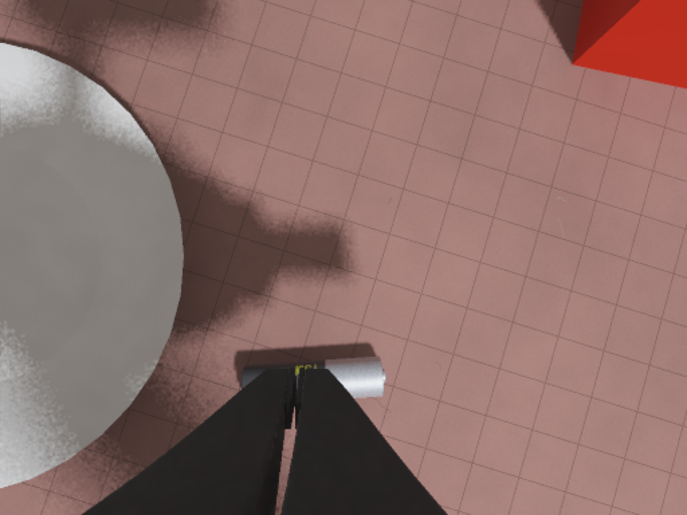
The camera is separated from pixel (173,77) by 20.1 cm.
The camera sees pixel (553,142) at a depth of 20.3 cm.
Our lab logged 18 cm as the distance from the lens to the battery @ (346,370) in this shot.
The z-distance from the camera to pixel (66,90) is 18.2 cm.
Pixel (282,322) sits 19.4 cm from the camera.
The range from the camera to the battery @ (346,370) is 18 cm.
